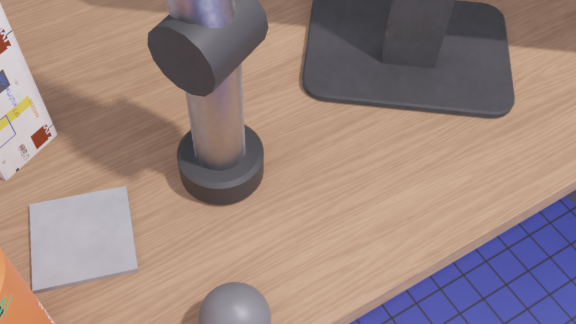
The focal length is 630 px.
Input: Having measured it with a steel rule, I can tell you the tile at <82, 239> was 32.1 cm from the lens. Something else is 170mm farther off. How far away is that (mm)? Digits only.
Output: 491
